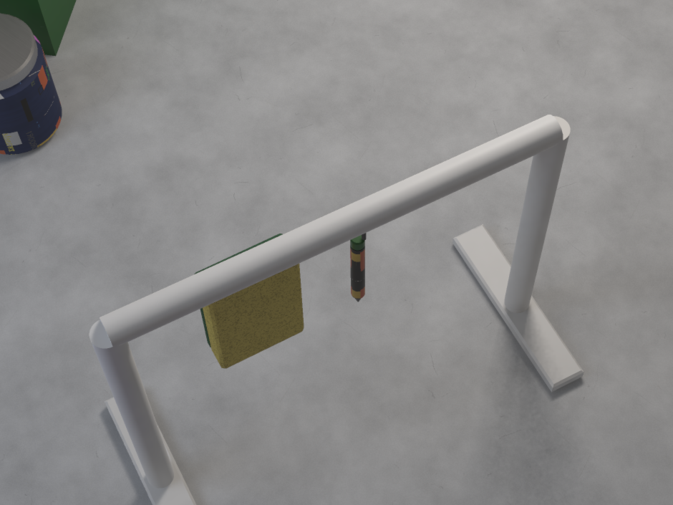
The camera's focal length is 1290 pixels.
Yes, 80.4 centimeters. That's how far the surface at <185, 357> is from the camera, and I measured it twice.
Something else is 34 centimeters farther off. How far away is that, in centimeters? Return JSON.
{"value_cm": 114.4}

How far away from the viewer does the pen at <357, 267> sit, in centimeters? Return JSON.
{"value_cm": 66.2}

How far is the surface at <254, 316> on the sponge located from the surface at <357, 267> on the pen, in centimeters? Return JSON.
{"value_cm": 5.9}

